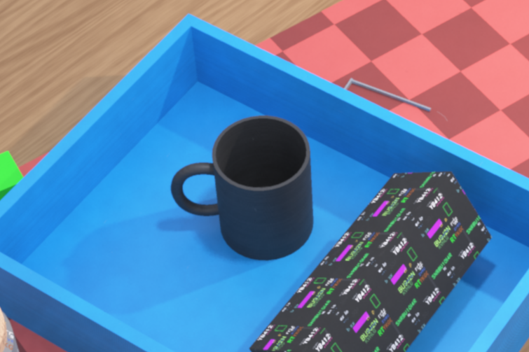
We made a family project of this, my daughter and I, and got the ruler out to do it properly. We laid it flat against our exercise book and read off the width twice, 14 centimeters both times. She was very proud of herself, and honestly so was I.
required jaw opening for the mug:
11 centimeters.
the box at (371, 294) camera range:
131 centimeters.
